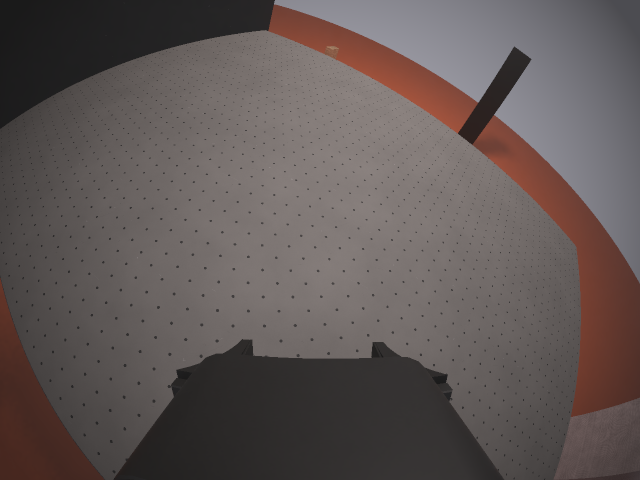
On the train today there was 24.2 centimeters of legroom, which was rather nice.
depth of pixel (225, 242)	21.9 centimeters.
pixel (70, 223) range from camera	18.2 centimeters.
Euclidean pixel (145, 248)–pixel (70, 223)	9.3 centimeters.
